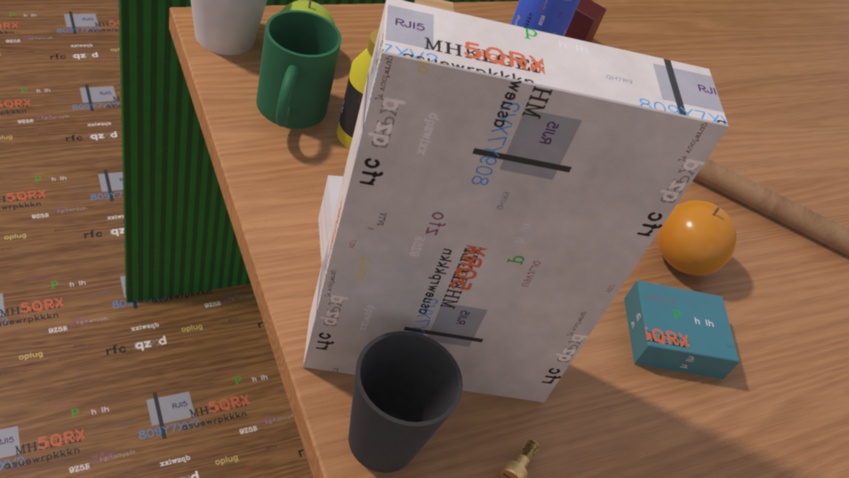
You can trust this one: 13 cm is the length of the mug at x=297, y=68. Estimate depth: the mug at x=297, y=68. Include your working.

True span ≈ 13.0 cm (your figure)
Edge pixels: (287, 127), (307, 11)
Apparent span = √((307 − 287)² + (127 − 11)²) = 118 px
Focal length ≈ 850 px
Depth = focal length × true span / apparent span = 850 × 13.0 / 118 = 93.6 cm
